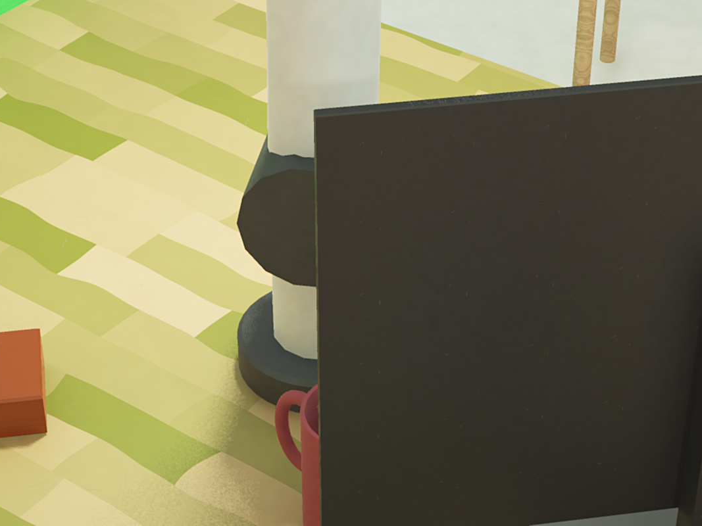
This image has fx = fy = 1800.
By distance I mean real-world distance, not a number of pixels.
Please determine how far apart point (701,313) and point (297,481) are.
36.6 centimetres
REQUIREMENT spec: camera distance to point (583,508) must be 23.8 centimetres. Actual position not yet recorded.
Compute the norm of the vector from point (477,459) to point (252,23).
86.1 centimetres
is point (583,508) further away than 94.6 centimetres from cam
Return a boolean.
True
